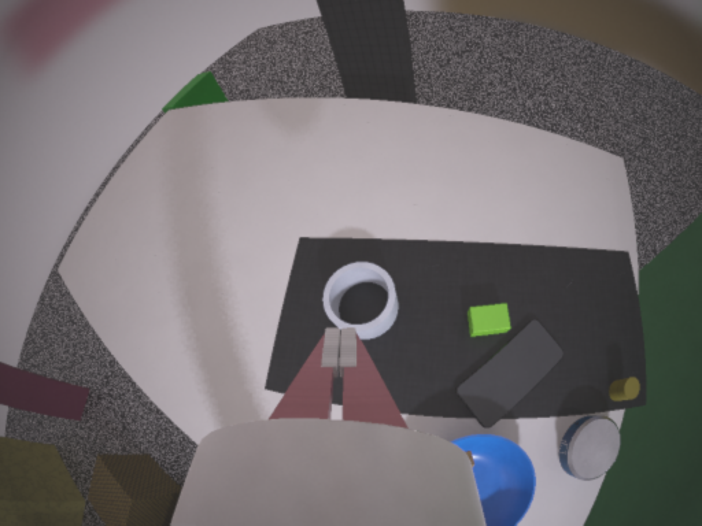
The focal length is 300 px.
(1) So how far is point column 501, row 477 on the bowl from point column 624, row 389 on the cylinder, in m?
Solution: 0.192m.
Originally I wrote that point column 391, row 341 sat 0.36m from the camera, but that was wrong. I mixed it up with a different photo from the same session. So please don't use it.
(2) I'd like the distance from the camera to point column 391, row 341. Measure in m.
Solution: 0.377m.
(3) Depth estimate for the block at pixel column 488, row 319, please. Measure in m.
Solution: 0.335m.
